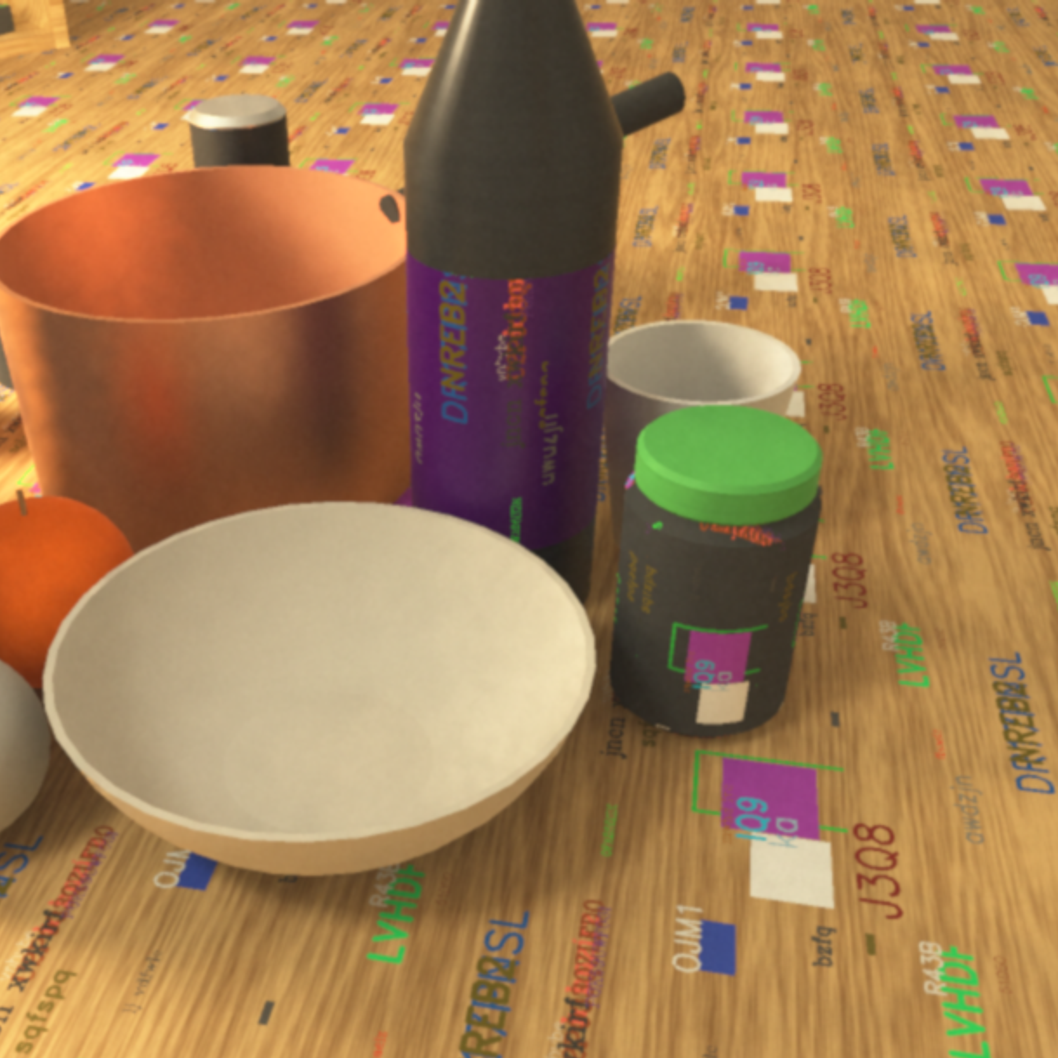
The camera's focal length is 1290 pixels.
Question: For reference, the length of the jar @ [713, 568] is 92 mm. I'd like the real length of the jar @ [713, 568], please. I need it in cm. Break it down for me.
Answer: Real size = 9.2 cm (from the question)
So the length is 9.2 cm.
